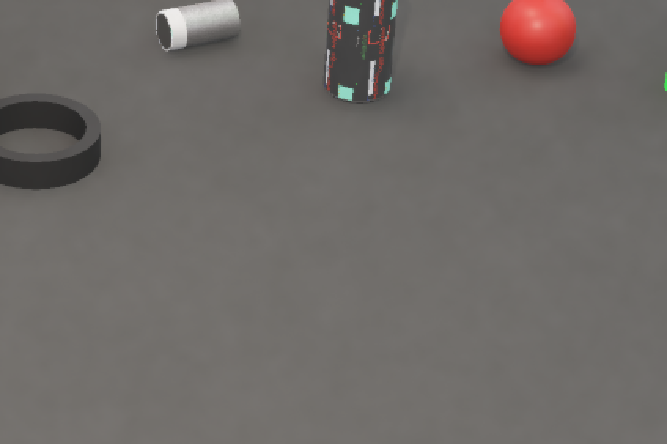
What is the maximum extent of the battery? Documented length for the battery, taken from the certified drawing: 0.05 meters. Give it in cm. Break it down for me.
Actual size = 5.0 cm, as given
There's nothing to calculate: the length is 5.0 cm.
